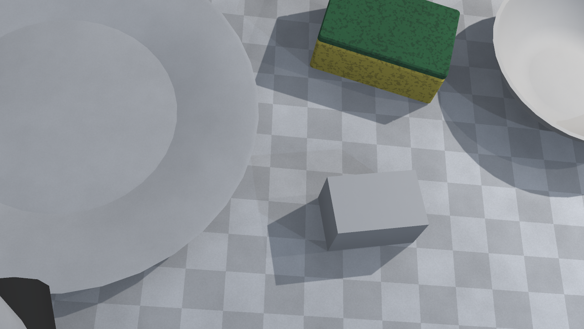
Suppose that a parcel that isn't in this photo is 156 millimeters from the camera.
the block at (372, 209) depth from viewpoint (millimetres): 425
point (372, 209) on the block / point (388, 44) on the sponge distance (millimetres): 122
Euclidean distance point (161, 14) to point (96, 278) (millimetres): 197
